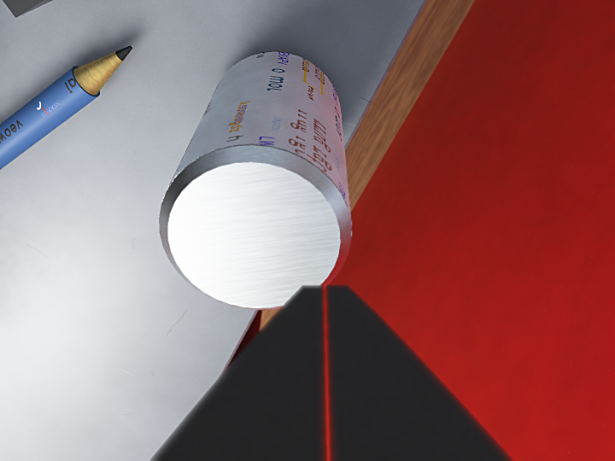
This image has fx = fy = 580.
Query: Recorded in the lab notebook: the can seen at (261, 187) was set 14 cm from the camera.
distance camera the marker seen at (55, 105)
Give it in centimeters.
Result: Measured from the camera, the marker seen at (55, 105) is 21 cm away.
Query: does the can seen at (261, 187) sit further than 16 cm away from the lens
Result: No
